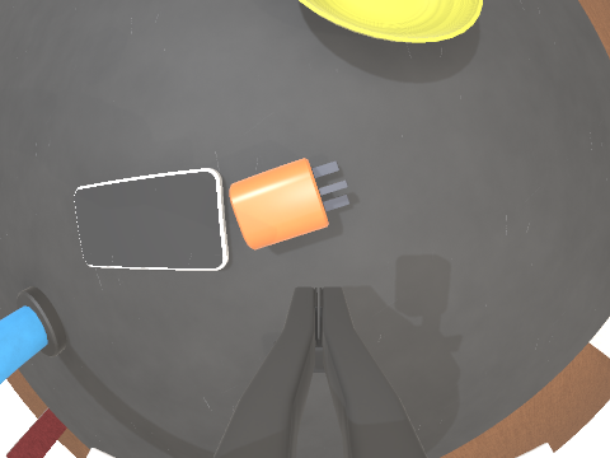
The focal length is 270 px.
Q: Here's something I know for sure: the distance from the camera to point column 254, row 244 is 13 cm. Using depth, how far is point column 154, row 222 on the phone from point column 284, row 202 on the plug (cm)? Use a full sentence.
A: As the crow flies, point column 154, row 222 on the phone to point column 284, row 202 on the plug is 8.9 cm.
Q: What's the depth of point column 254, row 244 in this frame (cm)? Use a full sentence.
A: The range from the camera to point column 254, row 244 is 13 cm.
